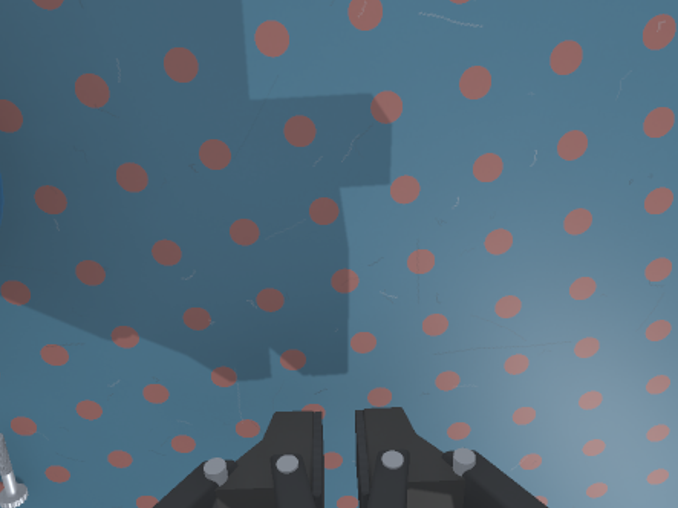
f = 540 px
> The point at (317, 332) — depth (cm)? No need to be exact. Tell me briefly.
The depth of the point at (317, 332) is 14 centimetres.
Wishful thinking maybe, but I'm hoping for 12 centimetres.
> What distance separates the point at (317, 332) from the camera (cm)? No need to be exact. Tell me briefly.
The z-distance from the camera to the point at (317, 332) is 14 centimetres.
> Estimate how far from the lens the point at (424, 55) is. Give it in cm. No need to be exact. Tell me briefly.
The point at (424, 55) sits 11 centimetres from the camera.
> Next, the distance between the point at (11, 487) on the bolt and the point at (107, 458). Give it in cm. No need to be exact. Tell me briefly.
The point at (11, 487) on the bolt and the point at (107, 458) are 3 centimetres apart.
